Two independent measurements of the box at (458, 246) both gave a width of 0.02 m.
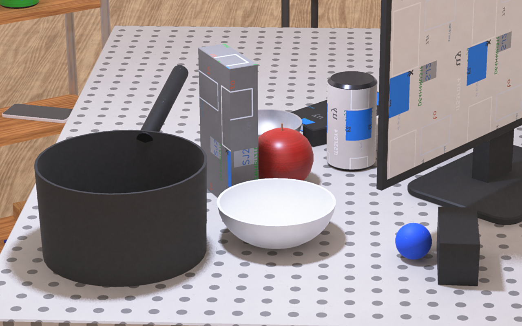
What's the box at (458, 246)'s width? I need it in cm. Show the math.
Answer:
Physical size ≈ 2.0 cm (as stated)
No estimate is needed, so the answer is 2.0 cm.
